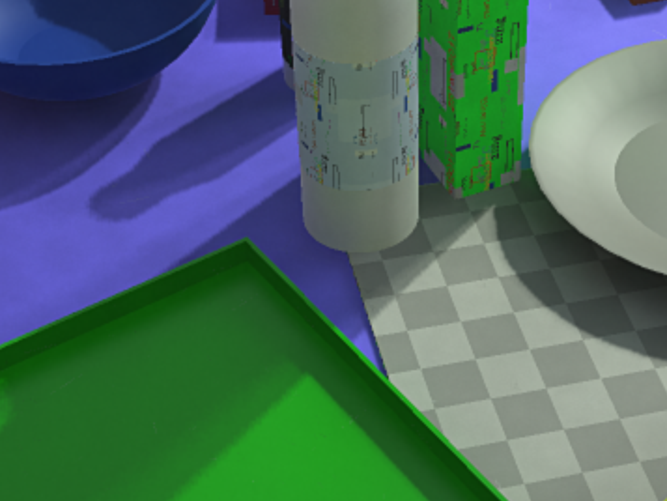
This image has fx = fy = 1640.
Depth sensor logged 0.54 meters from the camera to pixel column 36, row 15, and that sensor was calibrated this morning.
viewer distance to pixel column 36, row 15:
0.54 meters
